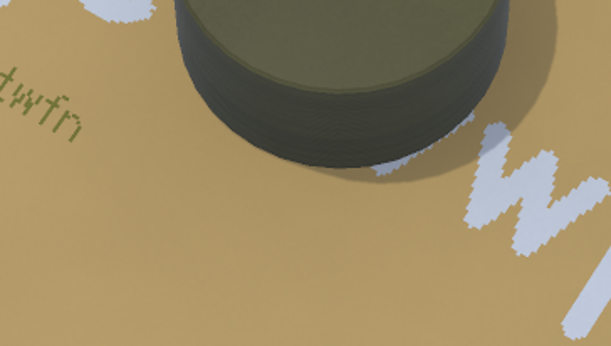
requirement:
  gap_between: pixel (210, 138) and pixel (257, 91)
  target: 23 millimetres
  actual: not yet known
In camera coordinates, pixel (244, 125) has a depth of 698 millimetres.
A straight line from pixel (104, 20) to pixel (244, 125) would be 34 millimetres long.
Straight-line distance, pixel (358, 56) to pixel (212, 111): 41 millimetres.
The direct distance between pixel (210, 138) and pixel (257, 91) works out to 27 millimetres.
